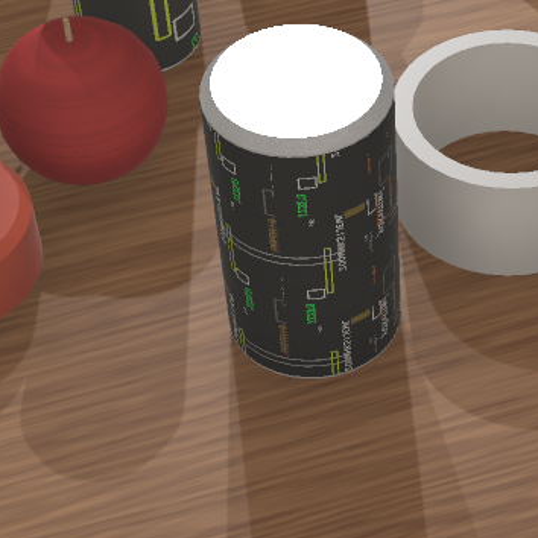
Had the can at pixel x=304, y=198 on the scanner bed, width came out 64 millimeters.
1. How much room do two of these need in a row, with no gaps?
128 millimeters
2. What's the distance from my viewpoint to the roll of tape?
approx. 782 millimeters
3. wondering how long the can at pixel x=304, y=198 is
approx. 131 millimeters
